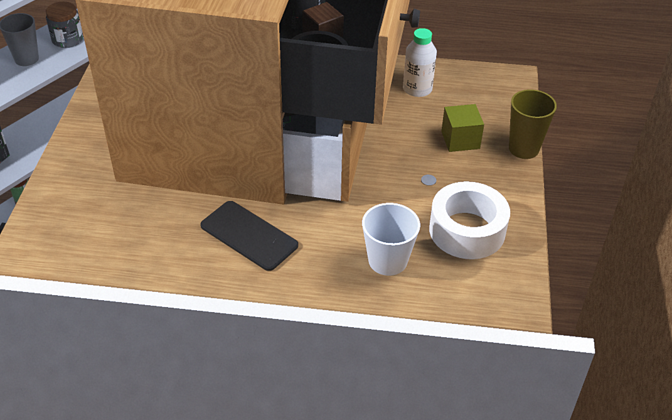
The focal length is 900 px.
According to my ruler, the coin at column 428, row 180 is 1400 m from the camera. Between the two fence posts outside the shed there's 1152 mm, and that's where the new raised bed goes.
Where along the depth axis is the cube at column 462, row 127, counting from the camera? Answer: 1456 mm
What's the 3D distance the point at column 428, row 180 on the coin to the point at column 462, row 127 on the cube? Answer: 104 mm
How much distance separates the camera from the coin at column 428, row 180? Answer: About 1439 mm, going by the photo. Is 1400 m a typo?
